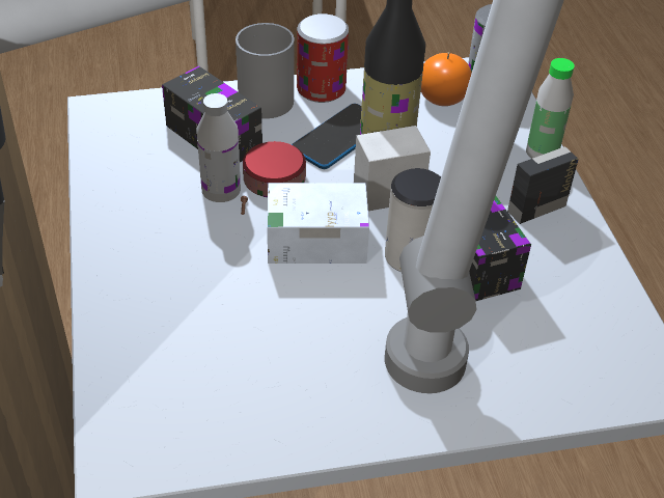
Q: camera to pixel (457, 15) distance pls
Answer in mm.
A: 3222
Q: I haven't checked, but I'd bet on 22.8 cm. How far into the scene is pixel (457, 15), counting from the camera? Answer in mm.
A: 3222
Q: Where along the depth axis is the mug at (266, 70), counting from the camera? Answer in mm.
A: 1388
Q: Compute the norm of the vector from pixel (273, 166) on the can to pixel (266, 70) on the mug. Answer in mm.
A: 157
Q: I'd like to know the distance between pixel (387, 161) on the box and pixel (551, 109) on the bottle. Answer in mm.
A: 244
